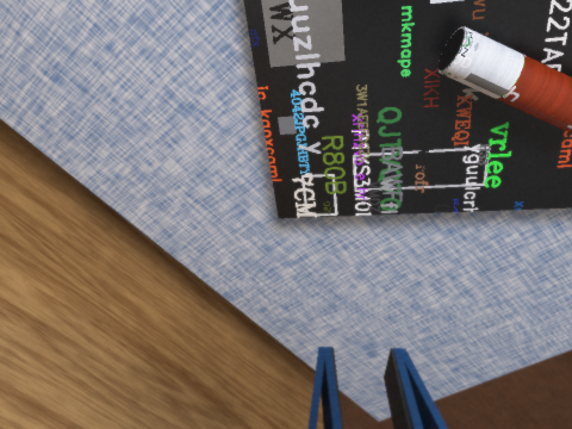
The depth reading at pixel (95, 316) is 38.1 centimetres.
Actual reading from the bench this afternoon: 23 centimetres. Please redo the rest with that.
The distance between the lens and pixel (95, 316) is 23 centimetres.
